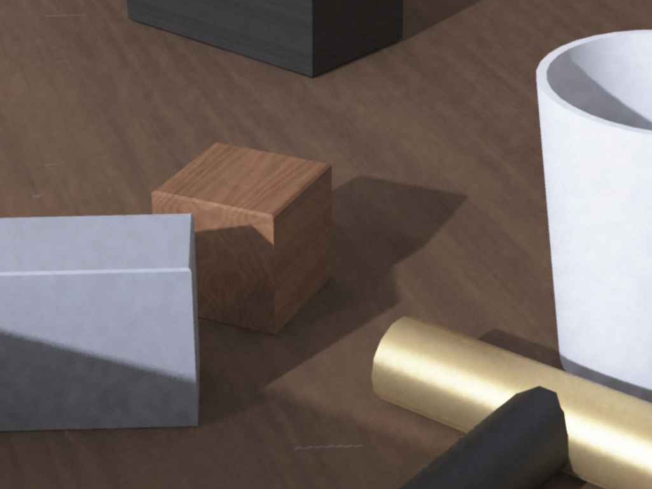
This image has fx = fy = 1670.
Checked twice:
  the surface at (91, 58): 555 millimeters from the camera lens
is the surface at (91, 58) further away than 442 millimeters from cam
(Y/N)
Y
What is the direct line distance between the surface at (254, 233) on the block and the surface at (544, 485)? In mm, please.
94 millimeters
